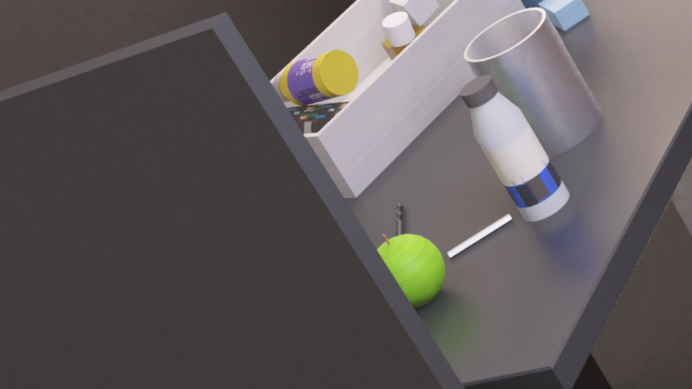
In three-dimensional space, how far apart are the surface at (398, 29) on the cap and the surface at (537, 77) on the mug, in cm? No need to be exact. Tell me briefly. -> 36 cm or so.
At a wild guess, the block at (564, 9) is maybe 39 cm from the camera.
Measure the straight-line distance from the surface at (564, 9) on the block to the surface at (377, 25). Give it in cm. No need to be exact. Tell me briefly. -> Around 27 cm.
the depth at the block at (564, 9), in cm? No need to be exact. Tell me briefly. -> About 223 cm from the camera.
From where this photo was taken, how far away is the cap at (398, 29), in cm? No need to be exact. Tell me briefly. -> Its depth is about 230 cm.
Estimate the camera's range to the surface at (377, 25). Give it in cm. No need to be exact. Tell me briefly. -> About 243 cm.
